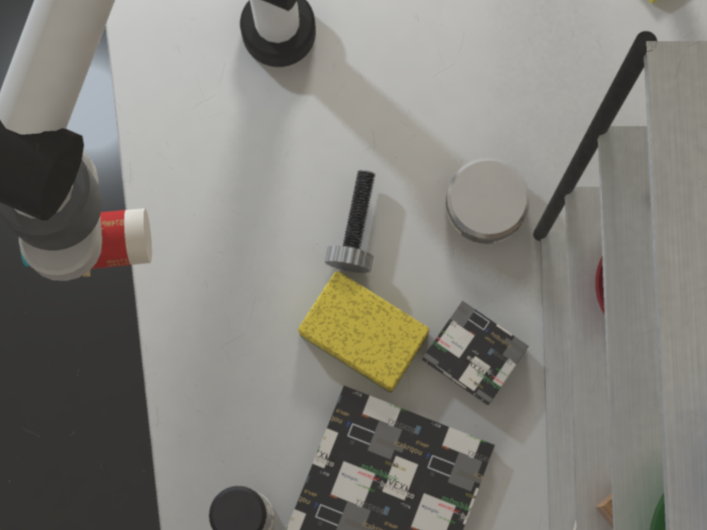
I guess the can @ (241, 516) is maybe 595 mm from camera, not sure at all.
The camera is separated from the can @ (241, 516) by 1365 mm.
